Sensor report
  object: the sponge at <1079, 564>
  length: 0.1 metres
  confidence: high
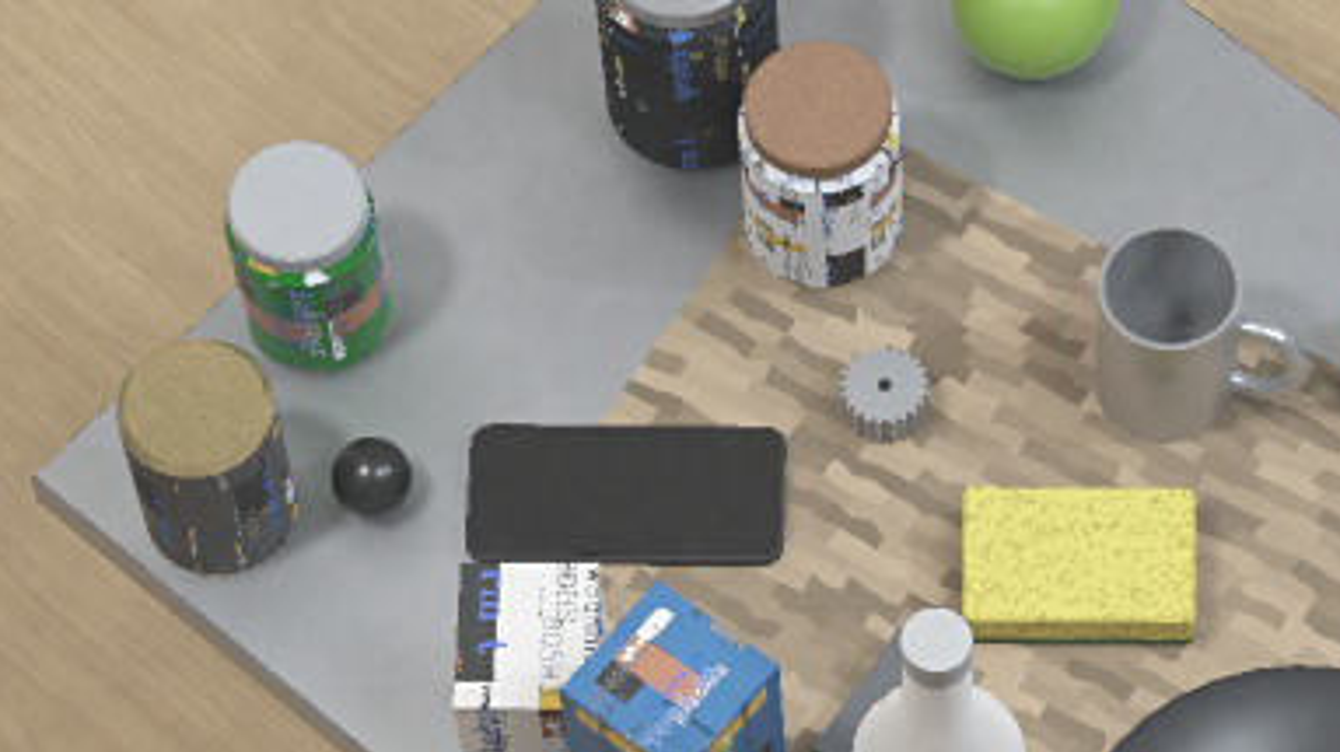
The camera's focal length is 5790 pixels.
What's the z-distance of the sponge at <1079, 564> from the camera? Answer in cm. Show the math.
Actual size ≈ 10.0 cm, as given
Endpoints: (963, 566), (1191, 566)
Apparent size = 1191 - 963 = 228 px
Depth = focal length × actual size / apparent size = 5790 × 10.0 / 228 = 253.9 cm
